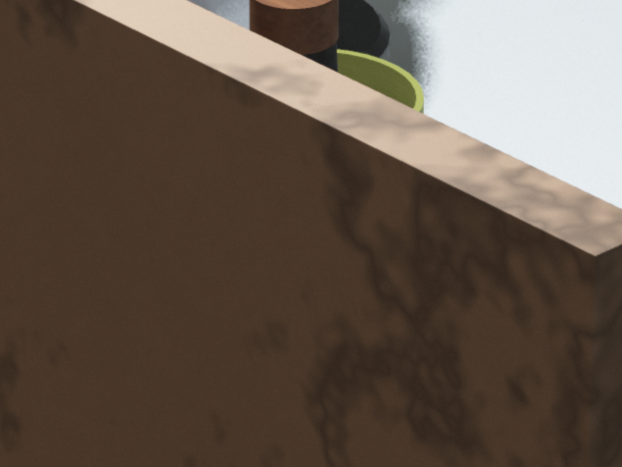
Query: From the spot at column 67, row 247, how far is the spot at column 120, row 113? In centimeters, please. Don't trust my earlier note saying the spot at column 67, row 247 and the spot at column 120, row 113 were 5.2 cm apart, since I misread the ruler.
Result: 5.1
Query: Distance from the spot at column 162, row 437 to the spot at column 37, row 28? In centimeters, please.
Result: 10.6
